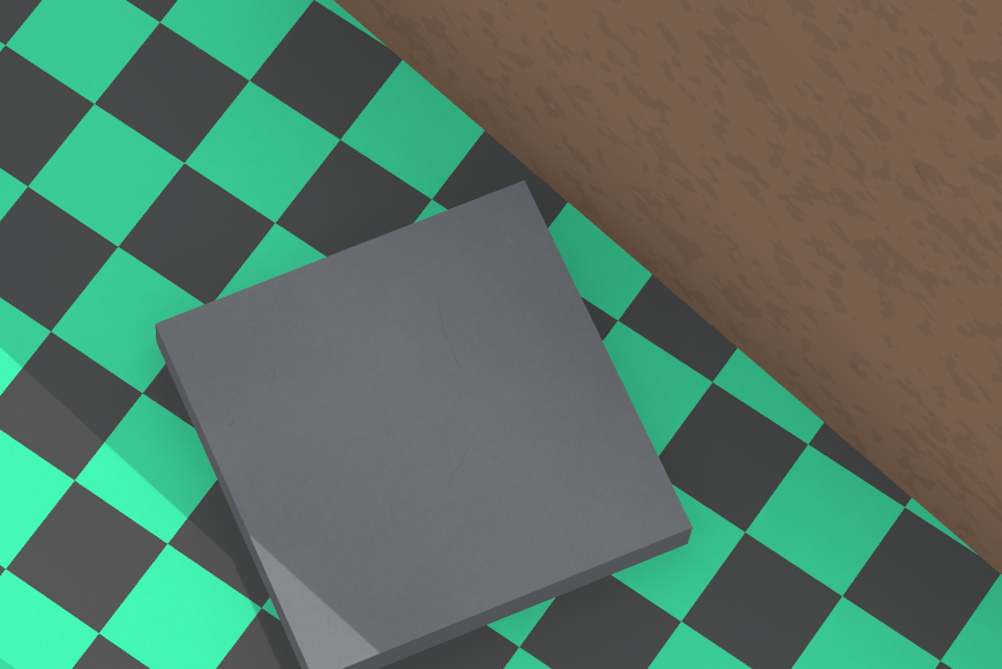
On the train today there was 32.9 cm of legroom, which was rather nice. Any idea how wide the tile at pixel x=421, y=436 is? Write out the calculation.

Depth ~ 64.0 cm
Opposite edges: (232, 510), (609, 357)
Apparent size = sqrt((609 - 232)**2 + (510 - 357)**2) = 407 px
Focal length ~ 4210 px
Actual size = depth * apparent size / focal length = 64.0 * 407 / 4210 = 6.2 cm
